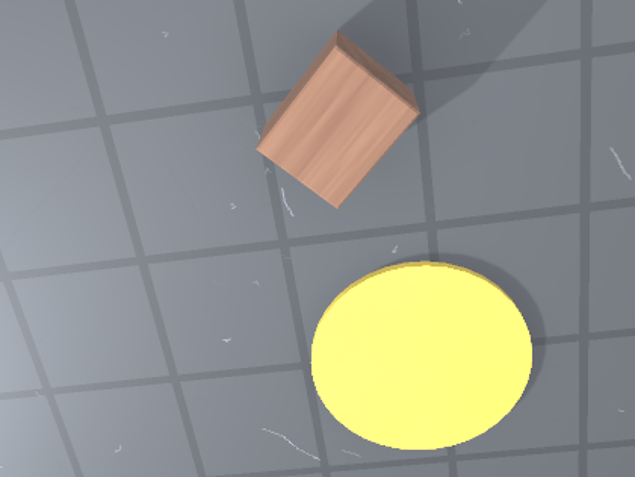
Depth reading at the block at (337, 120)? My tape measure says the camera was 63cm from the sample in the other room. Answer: 22.2cm
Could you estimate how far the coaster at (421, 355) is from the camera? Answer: 29.2cm
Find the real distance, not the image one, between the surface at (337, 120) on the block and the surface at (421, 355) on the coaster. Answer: 11.6cm
